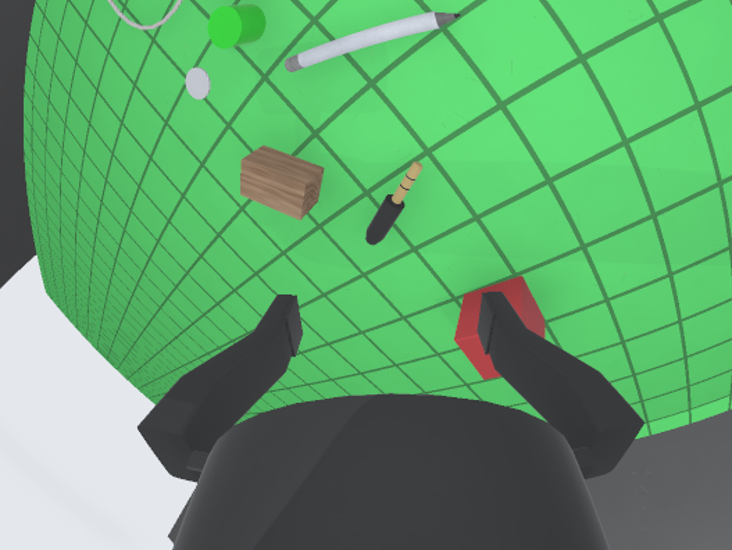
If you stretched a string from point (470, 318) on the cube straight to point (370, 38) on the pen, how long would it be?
0.177 m

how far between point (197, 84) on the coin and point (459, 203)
0.199 m

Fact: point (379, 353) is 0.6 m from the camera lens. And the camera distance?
0.6 m

